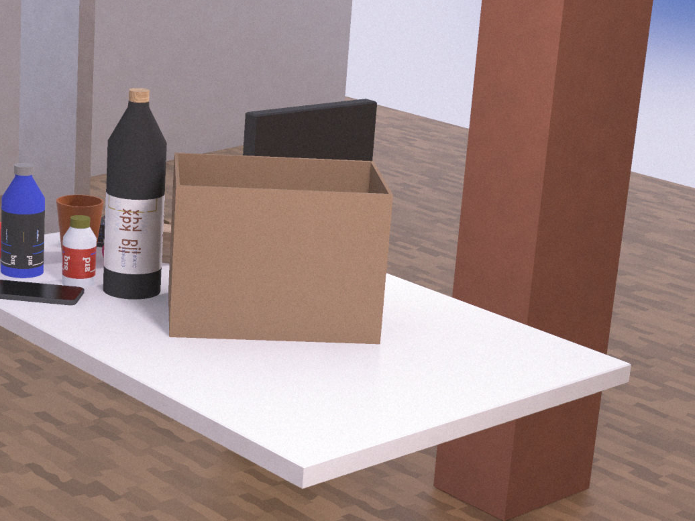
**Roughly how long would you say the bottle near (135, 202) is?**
0.32 m

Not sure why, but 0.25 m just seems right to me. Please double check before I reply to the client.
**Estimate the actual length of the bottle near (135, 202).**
0.32 m

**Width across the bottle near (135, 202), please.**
0.09 m

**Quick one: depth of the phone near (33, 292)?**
2.31 m

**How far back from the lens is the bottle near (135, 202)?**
2.29 m

